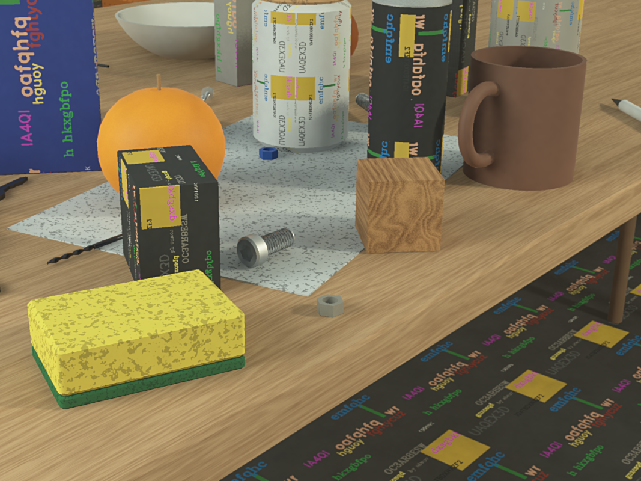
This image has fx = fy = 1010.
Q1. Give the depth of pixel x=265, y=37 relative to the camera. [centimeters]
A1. approximately 76.2 cm

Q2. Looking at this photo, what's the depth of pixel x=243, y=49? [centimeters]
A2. approximately 98.7 cm

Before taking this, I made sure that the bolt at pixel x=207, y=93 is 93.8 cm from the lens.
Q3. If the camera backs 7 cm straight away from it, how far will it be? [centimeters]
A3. 100.8 cm

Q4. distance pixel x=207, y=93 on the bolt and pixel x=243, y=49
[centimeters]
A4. approximately 7.6 cm

